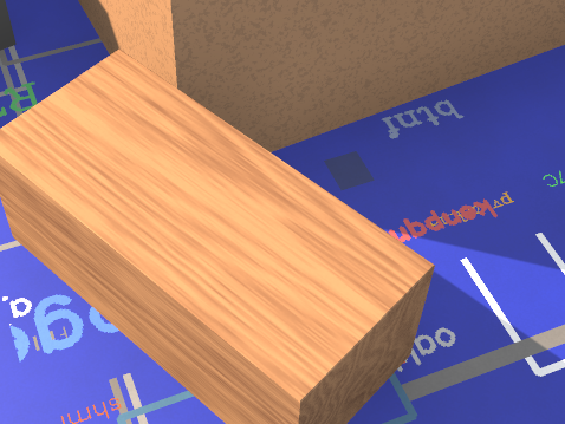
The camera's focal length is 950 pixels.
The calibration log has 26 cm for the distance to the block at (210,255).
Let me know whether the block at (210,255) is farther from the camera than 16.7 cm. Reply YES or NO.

YES

